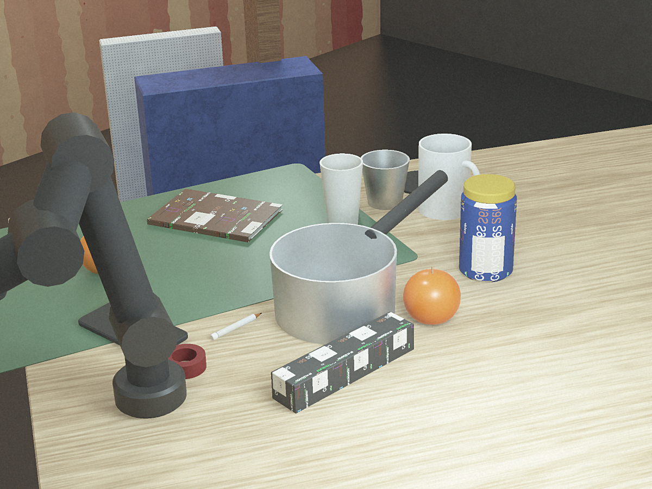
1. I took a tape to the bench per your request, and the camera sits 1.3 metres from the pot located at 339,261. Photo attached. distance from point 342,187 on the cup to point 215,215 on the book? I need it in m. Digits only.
0.18
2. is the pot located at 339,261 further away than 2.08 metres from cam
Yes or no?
no
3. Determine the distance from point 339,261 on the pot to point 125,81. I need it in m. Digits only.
1.63
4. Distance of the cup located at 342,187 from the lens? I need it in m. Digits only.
1.39
